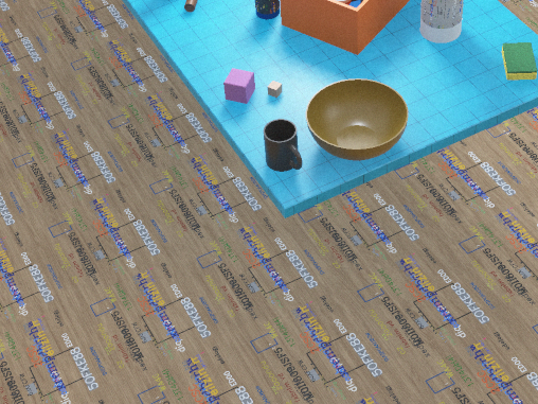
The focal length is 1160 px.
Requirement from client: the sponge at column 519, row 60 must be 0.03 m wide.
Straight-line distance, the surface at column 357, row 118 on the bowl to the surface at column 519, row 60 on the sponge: 0.37 m.
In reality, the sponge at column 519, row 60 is 0.06 m wide.
